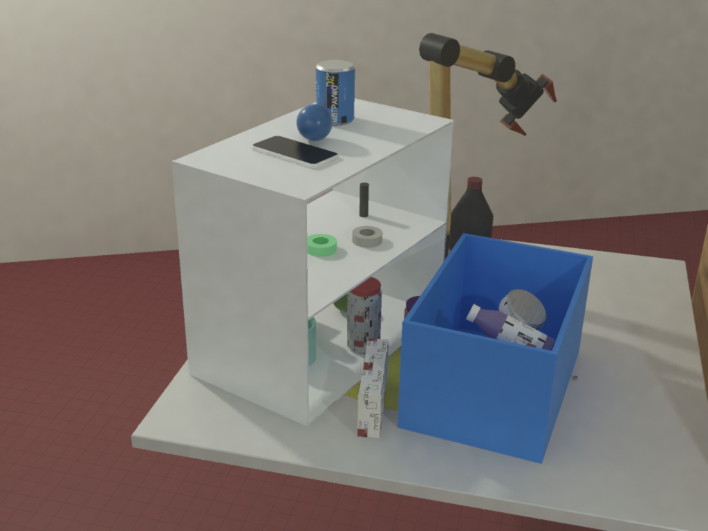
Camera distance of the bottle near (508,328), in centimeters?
The z-distance from the camera to the bottle near (508,328) is 159cm.

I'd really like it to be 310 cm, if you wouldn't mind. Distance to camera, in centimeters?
The camera is separated from the bottle near (508,328) by 159cm.

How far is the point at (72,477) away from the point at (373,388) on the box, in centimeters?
Between the point at (373,388) on the box and the point at (72,477), the distance is 152cm.

